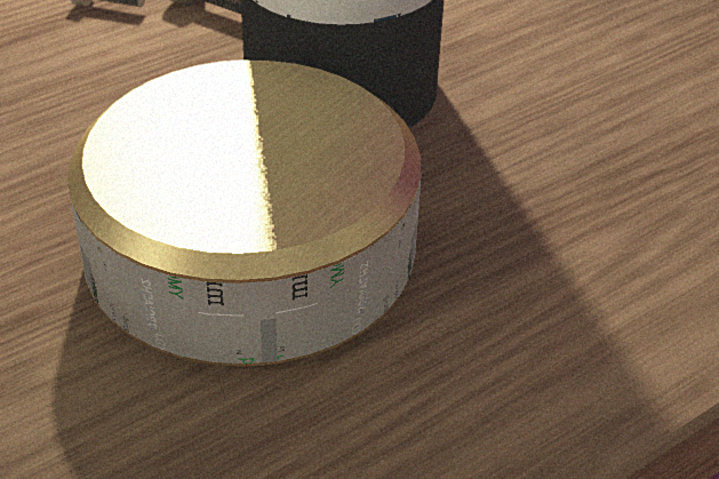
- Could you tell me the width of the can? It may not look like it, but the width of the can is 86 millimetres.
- 86 millimetres
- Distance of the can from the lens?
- The depth is 265 millimetres.
